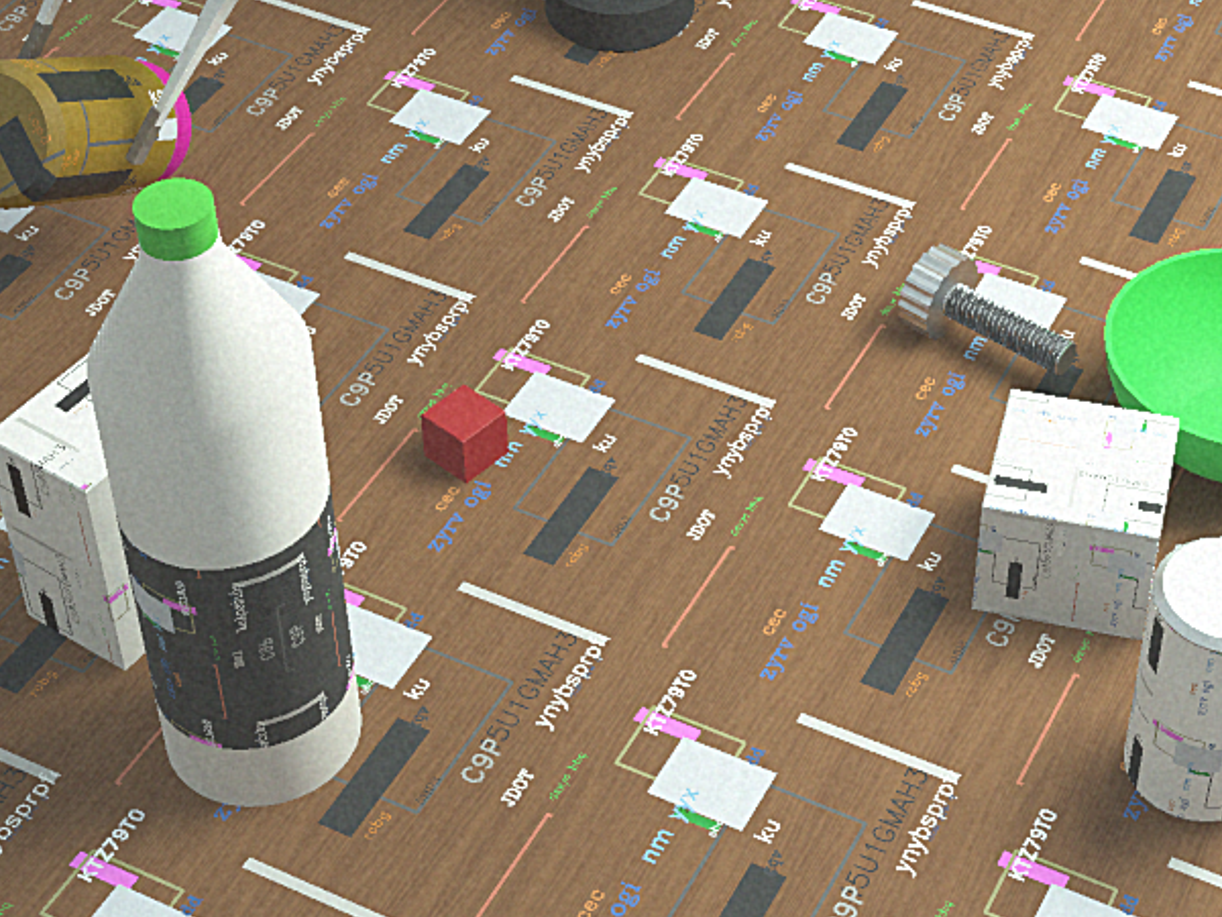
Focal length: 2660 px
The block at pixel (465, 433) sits 132 centimetres from the camera.
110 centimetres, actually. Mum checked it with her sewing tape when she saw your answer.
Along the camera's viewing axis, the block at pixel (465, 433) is 110 centimetres out.
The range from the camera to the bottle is 88 centimetres.
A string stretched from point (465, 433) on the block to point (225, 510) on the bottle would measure 22 centimetres.
